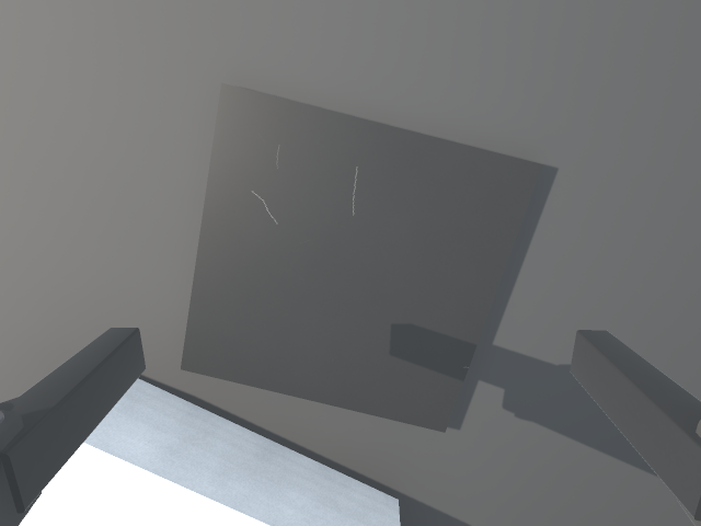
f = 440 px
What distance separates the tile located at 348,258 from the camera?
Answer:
roughly 15.4 centimetres
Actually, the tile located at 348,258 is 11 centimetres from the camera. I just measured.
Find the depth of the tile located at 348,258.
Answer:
11 centimetres
